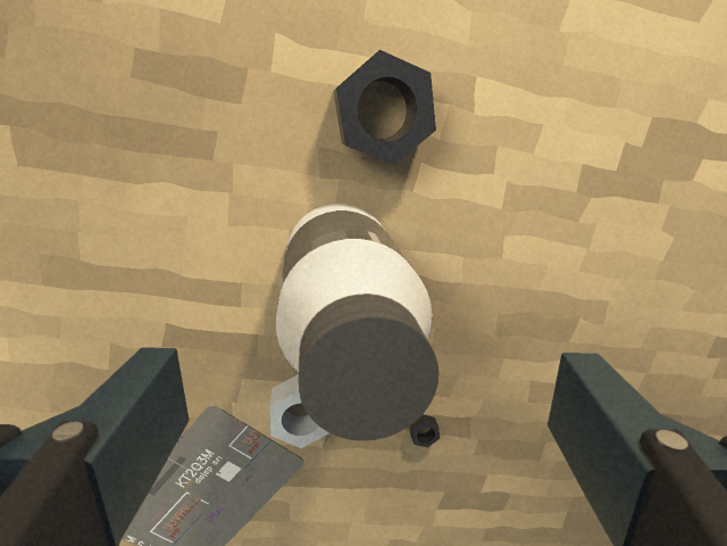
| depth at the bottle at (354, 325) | 9 centimetres |
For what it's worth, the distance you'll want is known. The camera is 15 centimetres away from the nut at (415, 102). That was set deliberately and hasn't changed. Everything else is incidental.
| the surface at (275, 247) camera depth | 17.5 centimetres |
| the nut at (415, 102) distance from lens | 15 centimetres |
